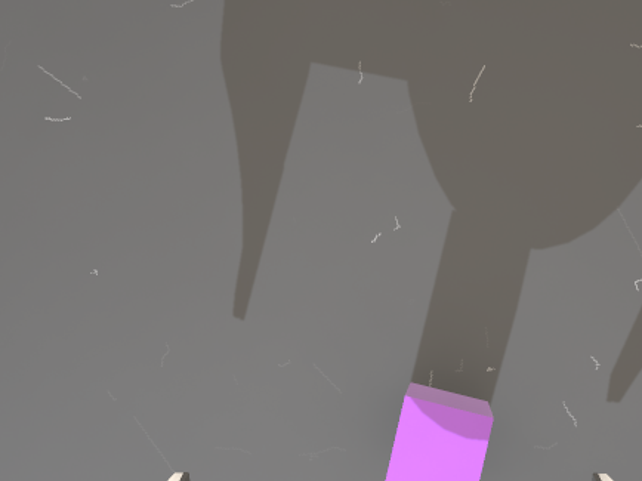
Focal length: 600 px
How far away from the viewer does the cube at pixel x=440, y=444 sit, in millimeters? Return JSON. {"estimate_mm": 152}
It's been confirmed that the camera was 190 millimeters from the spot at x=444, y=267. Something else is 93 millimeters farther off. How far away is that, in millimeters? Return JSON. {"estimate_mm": 283}
